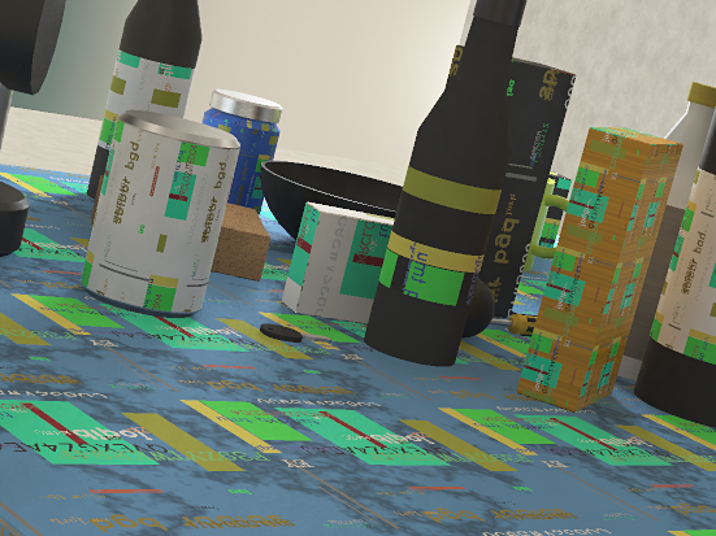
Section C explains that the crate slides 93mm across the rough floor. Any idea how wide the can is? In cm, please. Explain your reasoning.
Depth ~ 106.9 cm
Edge pixels: (98, 200), (220, 230)
Apparent span = sqrt((220 - 98)**2 + (230 - 200)**2) = 126 px
Focal length ~ 1820 px
Physical span = depth * apparent span / focal length = 106.9 * 126 / 1820 = 7.4 cm
